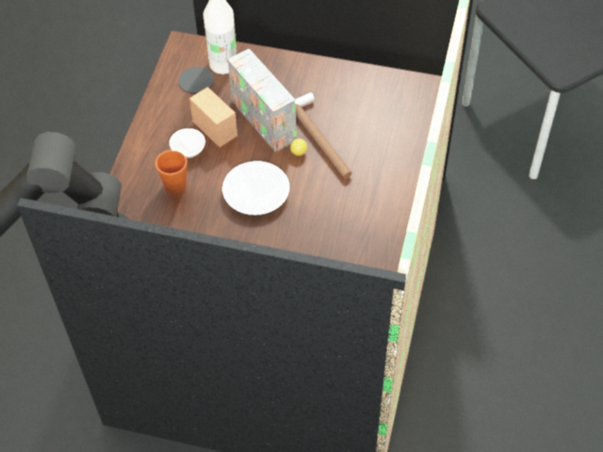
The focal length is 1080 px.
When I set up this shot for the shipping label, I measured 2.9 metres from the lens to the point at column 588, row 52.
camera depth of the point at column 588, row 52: 2.9 metres
